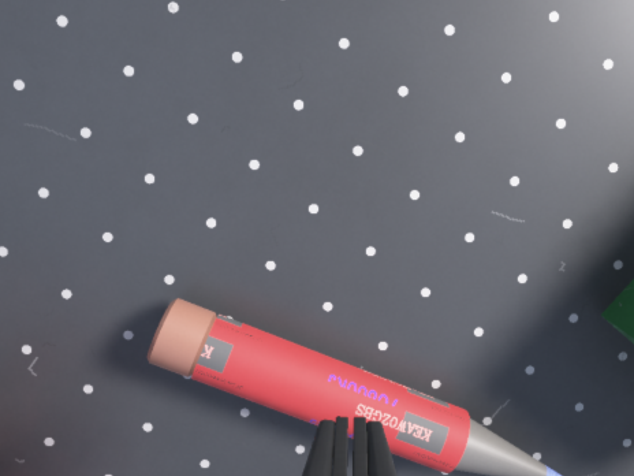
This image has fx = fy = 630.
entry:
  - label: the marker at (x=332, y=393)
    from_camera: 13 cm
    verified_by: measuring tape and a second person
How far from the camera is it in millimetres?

130 mm

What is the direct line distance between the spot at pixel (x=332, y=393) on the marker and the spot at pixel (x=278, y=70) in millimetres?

roughly 68 mm

